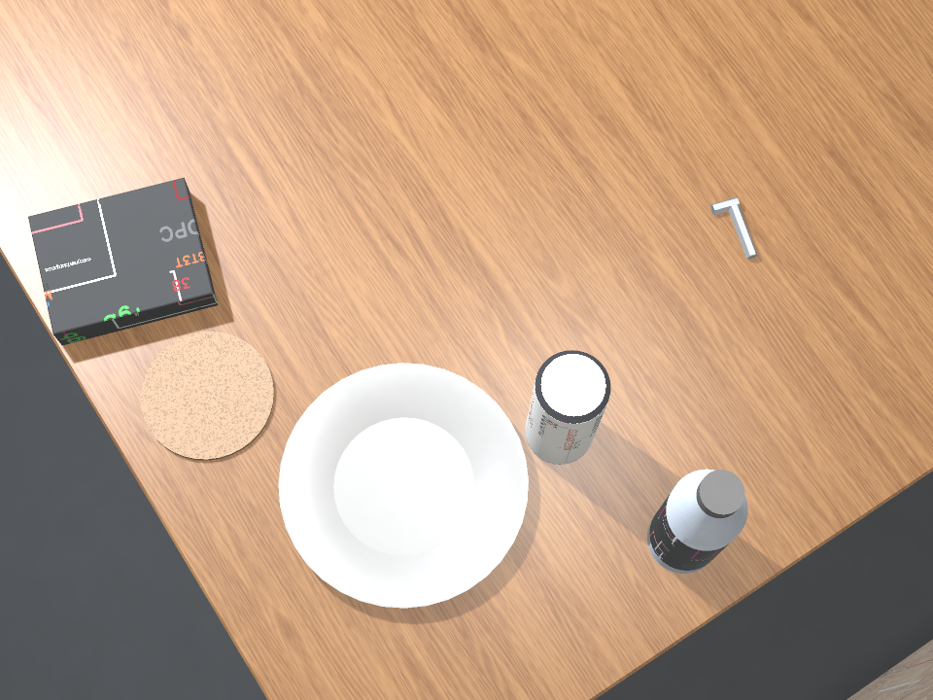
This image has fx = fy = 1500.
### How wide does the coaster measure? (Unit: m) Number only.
0.102

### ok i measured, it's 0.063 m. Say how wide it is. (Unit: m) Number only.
0.063

